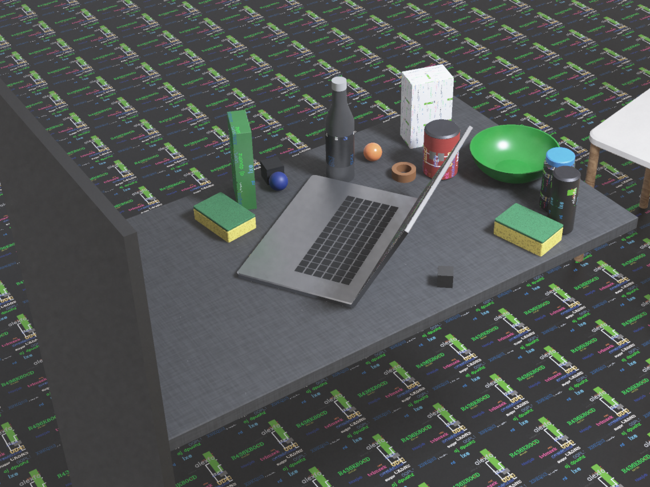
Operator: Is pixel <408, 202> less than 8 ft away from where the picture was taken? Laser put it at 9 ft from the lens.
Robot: no
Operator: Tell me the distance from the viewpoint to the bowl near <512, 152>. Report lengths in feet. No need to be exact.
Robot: 10
